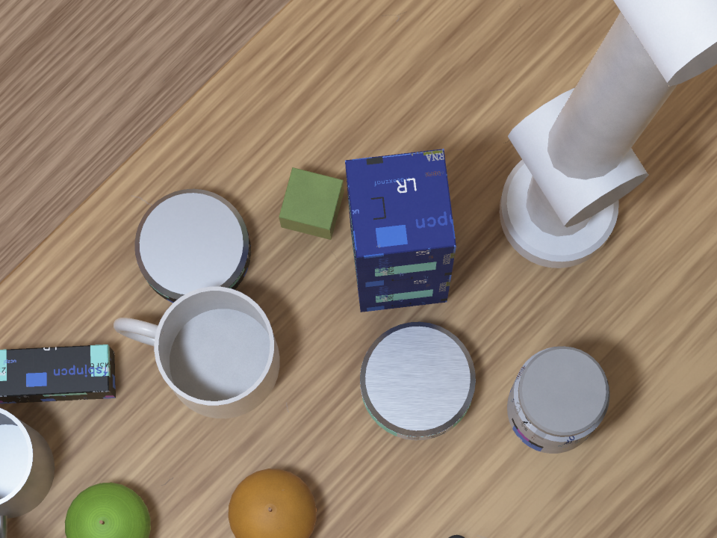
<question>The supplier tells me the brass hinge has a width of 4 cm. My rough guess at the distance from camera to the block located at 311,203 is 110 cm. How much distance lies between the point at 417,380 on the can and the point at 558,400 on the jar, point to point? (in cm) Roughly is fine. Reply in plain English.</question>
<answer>About 13 cm, straight-line.</answer>
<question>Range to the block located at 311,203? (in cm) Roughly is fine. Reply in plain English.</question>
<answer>The camera is 163 cm from the block located at 311,203.</answer>
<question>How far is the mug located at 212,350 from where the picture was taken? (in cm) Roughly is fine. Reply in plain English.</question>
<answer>It's about 165 cm away.</answer>
